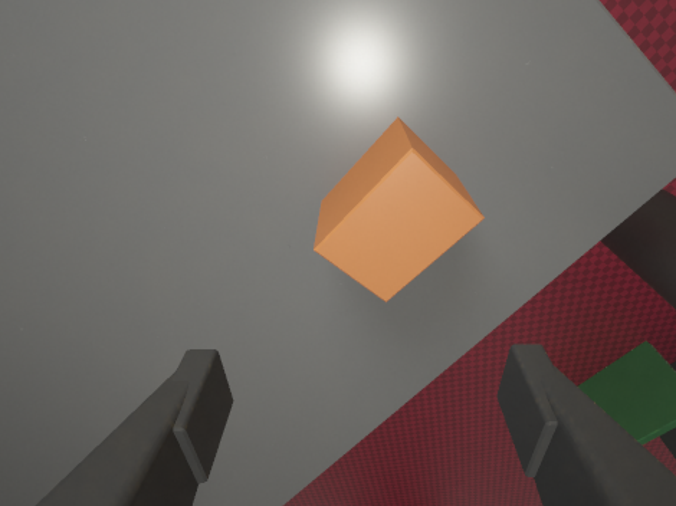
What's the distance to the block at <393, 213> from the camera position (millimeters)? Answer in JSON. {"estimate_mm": 203}
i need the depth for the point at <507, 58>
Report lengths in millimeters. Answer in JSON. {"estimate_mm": 226}
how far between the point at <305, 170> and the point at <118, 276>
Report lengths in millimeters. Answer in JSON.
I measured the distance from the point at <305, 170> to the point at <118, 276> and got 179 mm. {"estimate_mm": 179}
